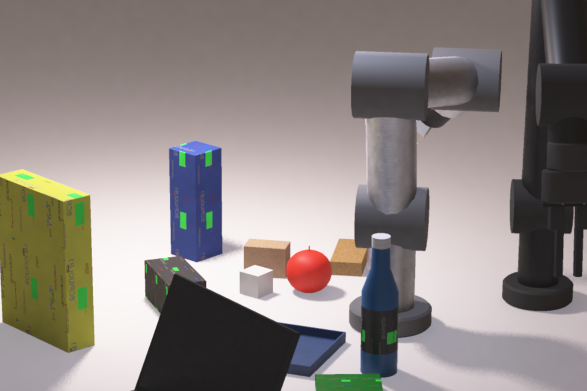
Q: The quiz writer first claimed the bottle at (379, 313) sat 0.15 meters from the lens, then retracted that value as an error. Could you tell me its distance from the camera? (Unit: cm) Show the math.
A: Physical size: about 5.9 cm
Edges: (361, 305), (398, 305)
Size in pixels = 398 - 361 = 37 px
Focal length: about 2100 px
Distance from the camera = focal length * physical size / size in pixels = 2100 * 5.9 / 37 = 334.9 cm
